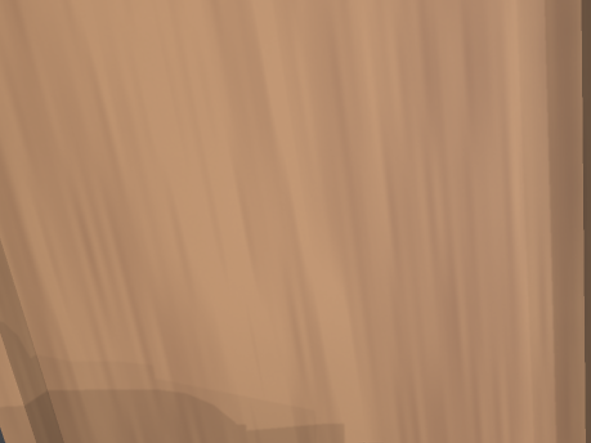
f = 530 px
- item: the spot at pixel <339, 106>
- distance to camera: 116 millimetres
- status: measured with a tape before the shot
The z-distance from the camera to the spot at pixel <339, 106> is 116 millimetres.
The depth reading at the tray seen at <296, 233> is 122 millimetres.
